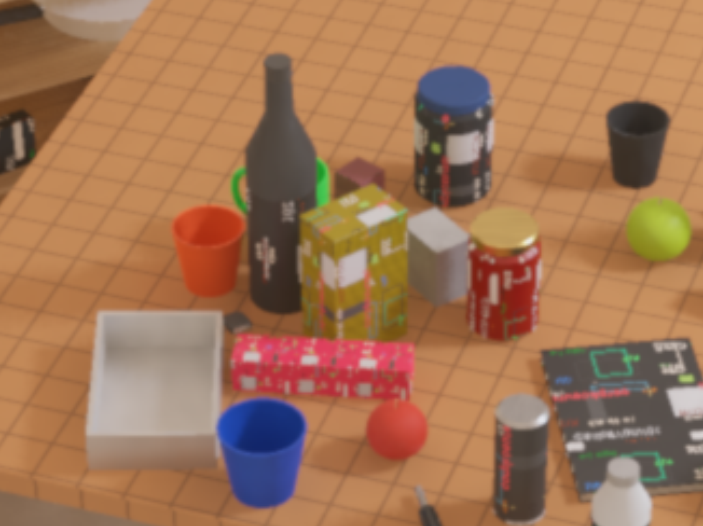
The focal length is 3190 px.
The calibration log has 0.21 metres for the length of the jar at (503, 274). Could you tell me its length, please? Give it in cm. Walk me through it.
Real span: about 21.0 cm (given)
No estimate is needed, so the answer is 21.0 cm.
